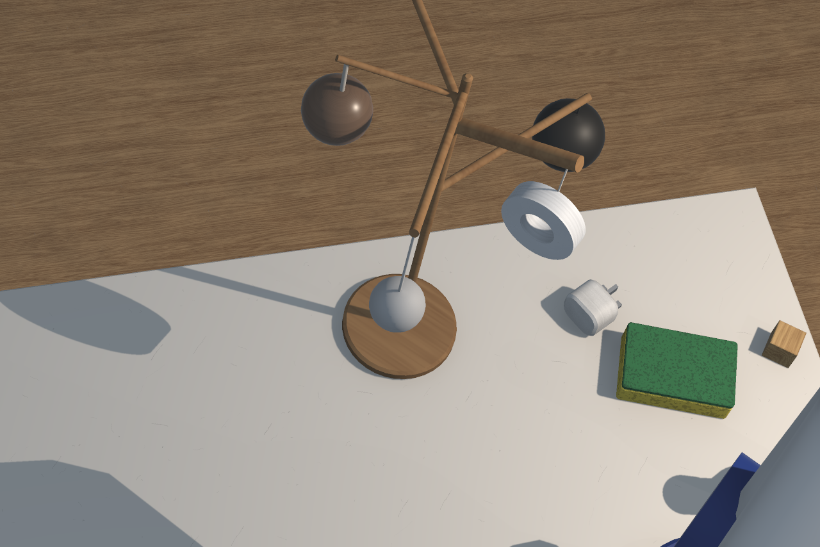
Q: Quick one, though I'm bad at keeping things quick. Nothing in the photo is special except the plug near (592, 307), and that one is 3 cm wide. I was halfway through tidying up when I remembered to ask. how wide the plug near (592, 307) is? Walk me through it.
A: Real size ≈ 3.0 cm, as given
Answer: 3.0 cm
